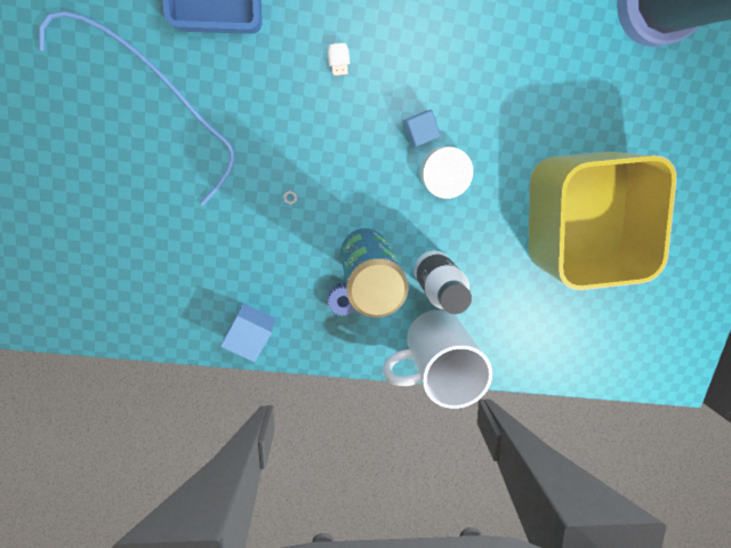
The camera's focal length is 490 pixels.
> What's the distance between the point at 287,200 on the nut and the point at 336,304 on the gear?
12.4 centimeters
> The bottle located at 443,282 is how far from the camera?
47 centimeters
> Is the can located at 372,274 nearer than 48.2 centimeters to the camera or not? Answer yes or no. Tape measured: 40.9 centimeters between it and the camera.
Yes
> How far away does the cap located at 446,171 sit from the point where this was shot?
50.2 centimeters
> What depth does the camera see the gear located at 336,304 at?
53.8 centimeters
